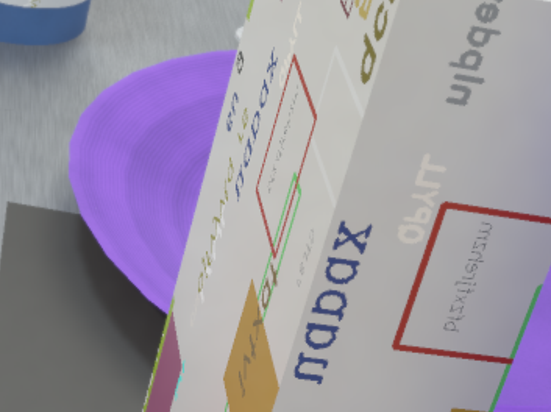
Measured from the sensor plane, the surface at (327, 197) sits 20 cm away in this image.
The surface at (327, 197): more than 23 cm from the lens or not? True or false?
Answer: false
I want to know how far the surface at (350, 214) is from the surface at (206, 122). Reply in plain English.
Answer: 21 cm
